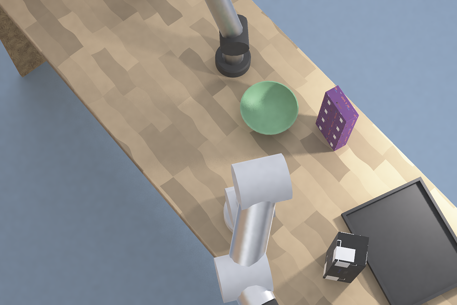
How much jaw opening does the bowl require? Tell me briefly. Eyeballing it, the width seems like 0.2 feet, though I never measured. My estimate is 0.5 feet.
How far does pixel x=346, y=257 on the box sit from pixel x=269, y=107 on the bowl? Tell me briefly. Close to 1.6 feet.
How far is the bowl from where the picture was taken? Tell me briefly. Estimated at 6.3 feet.
